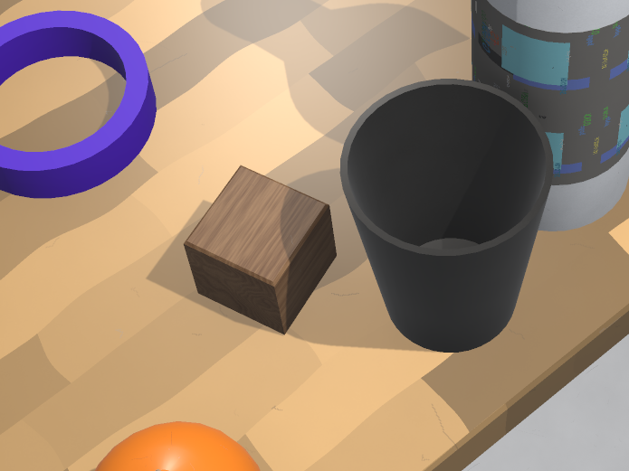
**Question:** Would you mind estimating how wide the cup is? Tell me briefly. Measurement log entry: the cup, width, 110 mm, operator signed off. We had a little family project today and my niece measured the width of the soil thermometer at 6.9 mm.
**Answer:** 110 mm wide.

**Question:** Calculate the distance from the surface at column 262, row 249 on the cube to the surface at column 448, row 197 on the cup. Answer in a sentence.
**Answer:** I get 120 mm.

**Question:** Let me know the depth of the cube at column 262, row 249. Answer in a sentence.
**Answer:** It's 930 mm away.

